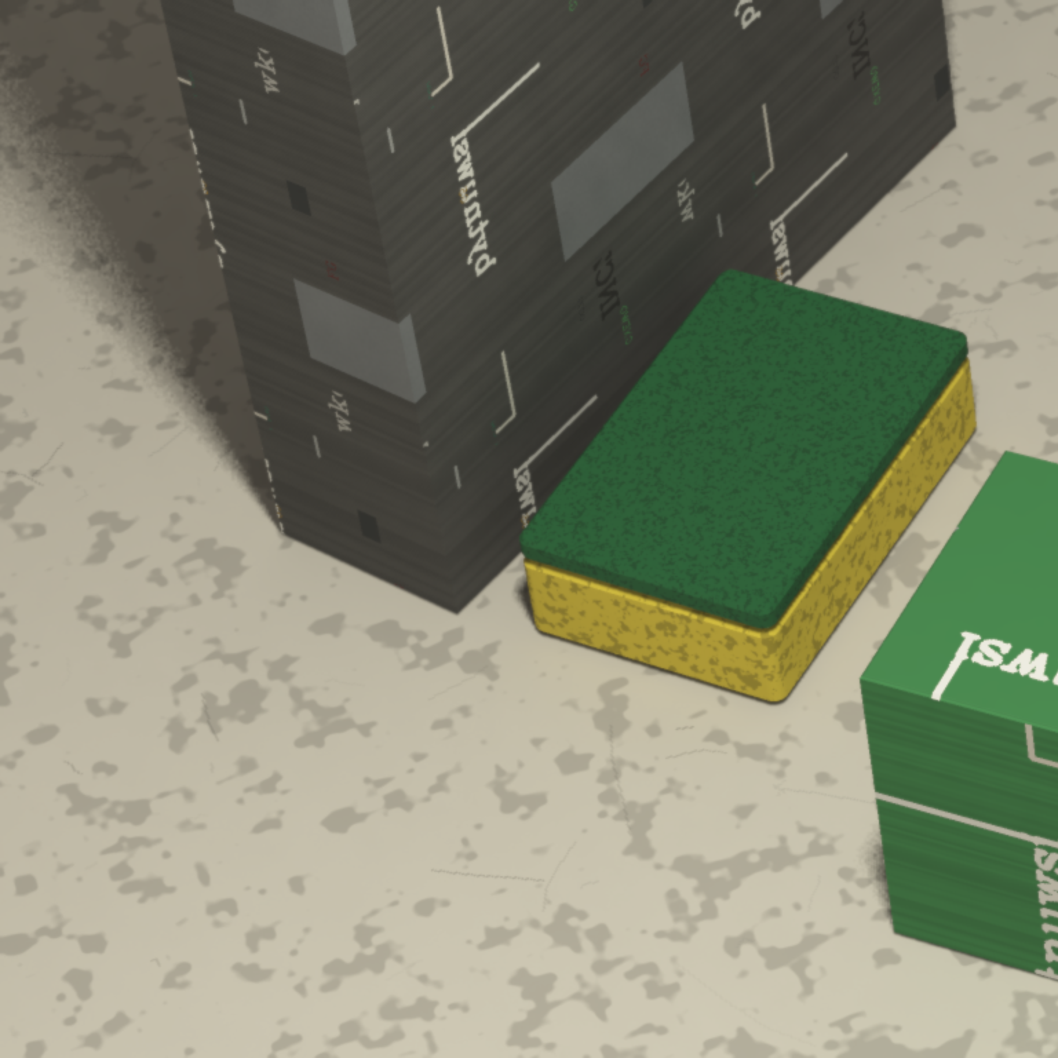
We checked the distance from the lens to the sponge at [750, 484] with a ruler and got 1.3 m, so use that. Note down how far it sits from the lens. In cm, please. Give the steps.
Distance ≈ 130.0 cm (given)
So the depth is 130.0 cm.
